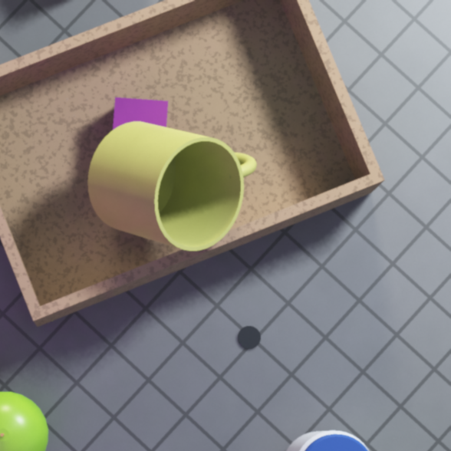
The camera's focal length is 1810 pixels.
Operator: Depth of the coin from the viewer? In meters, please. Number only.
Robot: 1.5
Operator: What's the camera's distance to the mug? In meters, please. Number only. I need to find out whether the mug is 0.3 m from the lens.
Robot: 1.5
